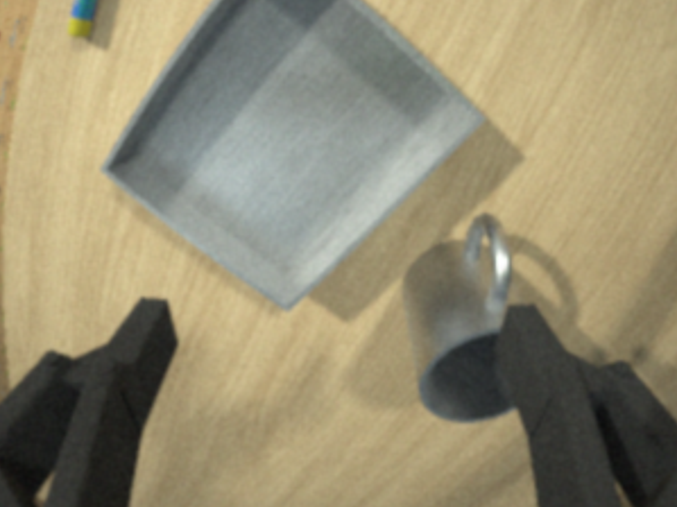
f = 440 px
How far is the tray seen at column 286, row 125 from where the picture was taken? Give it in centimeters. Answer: I'd say 23.4 cm.
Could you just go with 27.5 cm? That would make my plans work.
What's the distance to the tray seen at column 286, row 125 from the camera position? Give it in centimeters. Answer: 23.4 cm.
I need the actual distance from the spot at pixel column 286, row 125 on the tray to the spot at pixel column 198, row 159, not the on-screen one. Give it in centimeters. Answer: Straight line: 5.6 cm.
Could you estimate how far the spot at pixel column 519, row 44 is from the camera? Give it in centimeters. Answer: I'd estimate 21 cm.
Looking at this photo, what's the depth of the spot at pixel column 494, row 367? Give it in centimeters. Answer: Somewhere near 25.8 cm.
